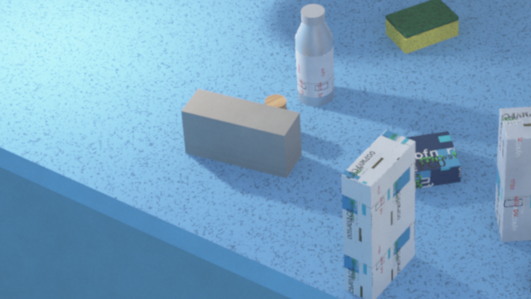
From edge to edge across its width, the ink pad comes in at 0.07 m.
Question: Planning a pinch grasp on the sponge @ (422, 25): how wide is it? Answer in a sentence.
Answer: I'd estimate 0.06 m.

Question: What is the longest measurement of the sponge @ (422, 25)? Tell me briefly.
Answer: Approximately 0.1 m.

